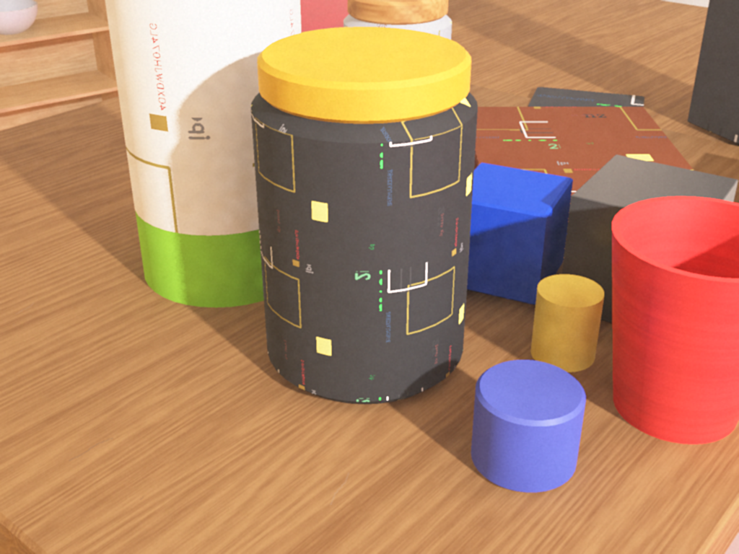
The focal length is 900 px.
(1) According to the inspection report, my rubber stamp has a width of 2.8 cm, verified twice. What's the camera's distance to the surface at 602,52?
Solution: about 84.7 cm
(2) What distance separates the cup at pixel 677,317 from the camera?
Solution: about 32 cm
